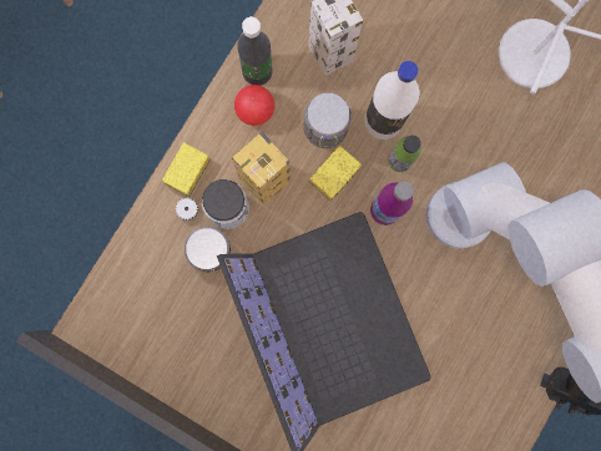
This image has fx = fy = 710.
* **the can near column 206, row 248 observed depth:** 134.5 centimetres
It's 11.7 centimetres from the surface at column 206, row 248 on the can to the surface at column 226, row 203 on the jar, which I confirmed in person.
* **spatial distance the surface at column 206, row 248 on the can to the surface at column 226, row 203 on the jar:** 11.7 centimetres
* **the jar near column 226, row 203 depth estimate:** 128 centimetres
